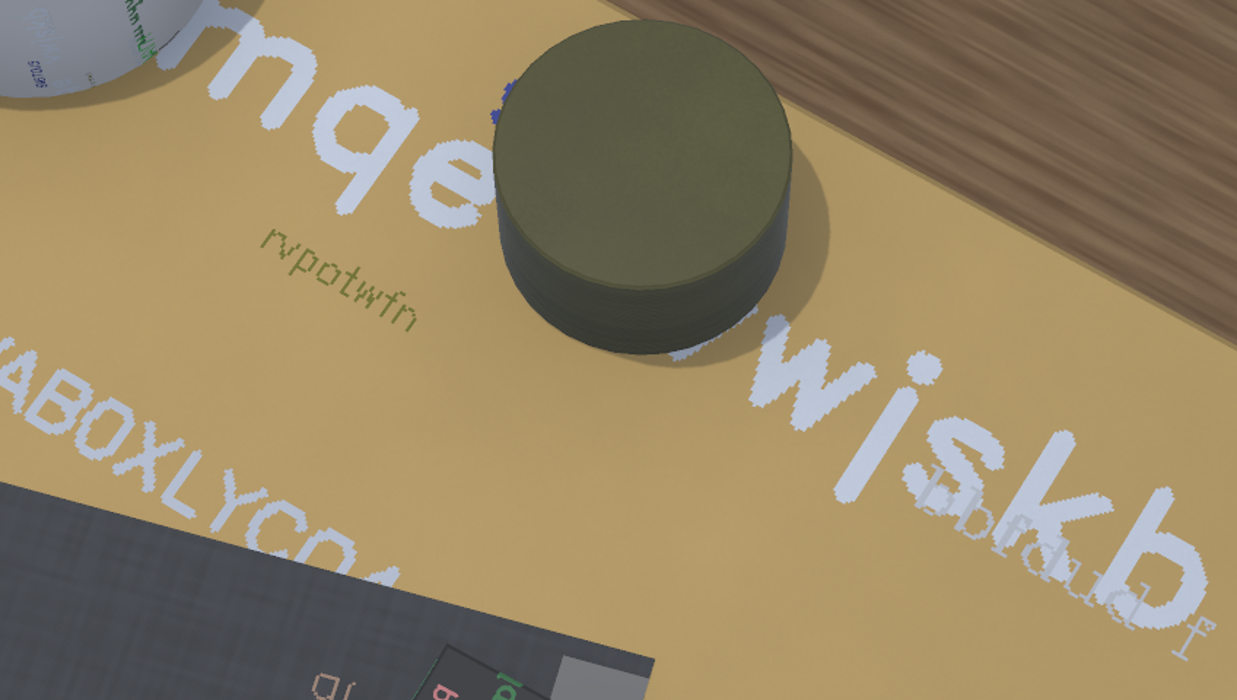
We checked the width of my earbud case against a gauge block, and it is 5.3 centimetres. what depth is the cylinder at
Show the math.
True size ~ 5.6 cm
Edges: (496, 195), (790, 178)
Size in pixels = sqrt((790 - 496)**2 + (195 - 178)**2) = 294 px
Focal length ~ 3560 px
Distance = focal length * true size / size in pixels = 3560 * 5.6 / 294 = 67.8 cm
